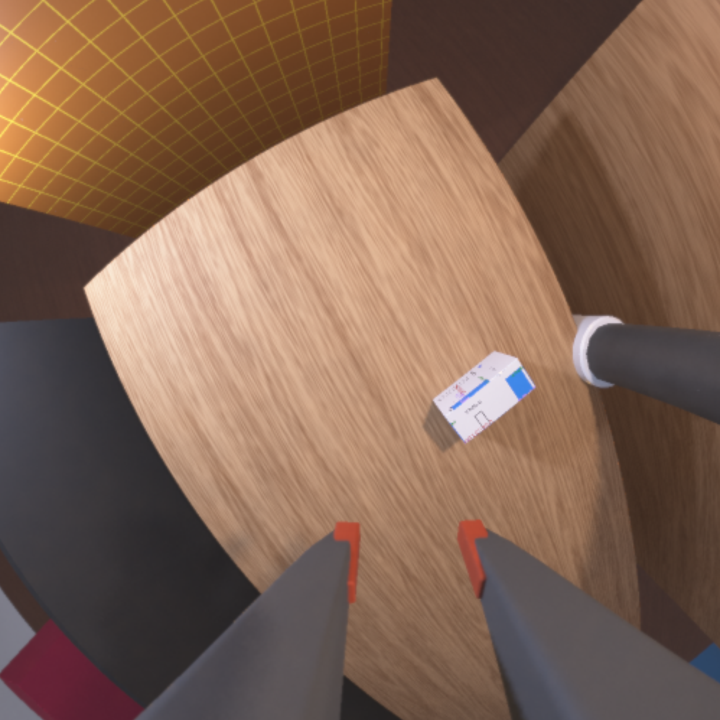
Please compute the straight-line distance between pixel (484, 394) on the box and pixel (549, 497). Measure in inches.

8.7 in

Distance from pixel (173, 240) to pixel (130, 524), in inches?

15.8 in

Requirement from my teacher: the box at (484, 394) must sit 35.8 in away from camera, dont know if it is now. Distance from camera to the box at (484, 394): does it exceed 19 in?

no

